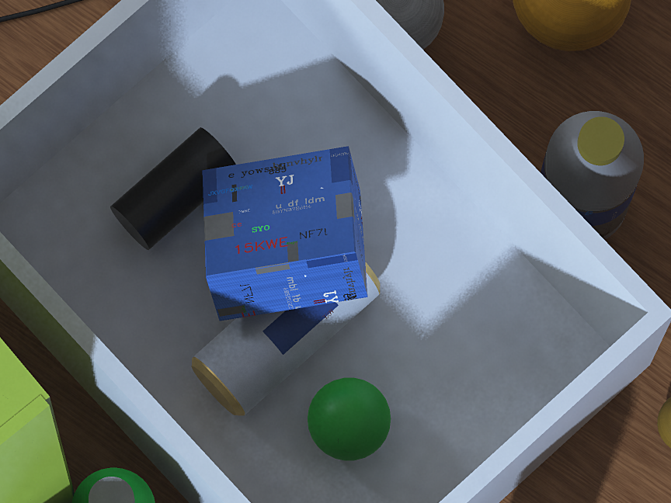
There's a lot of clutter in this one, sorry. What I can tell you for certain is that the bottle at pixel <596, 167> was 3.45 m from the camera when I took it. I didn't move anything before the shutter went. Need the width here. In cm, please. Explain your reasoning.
Distance = 345.0 cm (from the question)
Endpoints: (565, 199), (635, 132)
Apparent span = sqrt((635 - 565)^2 + (199 - 132)^2) = 97 px
Focal length: about 4110 px
True span = distance * apparent span / focal length = 345.0 * 97 / 4110 = 8.1 cm
